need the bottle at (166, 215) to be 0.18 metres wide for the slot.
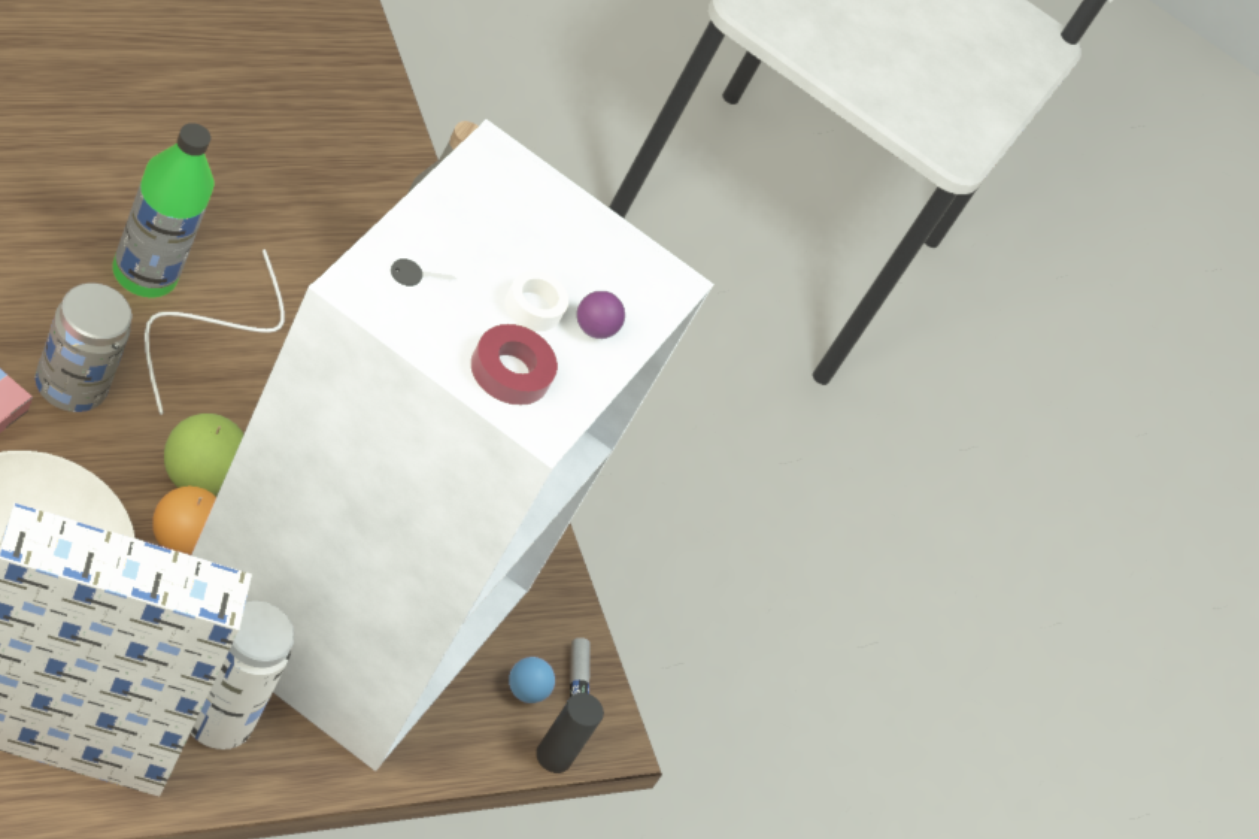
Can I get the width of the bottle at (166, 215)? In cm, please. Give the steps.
Distance ≈ 275.2 cm
Edge pixels: (136, 198), (201, 221)
Size in the image = √((201 - 136)² + (221 - 198)²) = 69 px
Focal length ≈ 2870 px
True size = distance · size in the image / focal length = 275.2 · 69 / 2870 = 6.6 cm
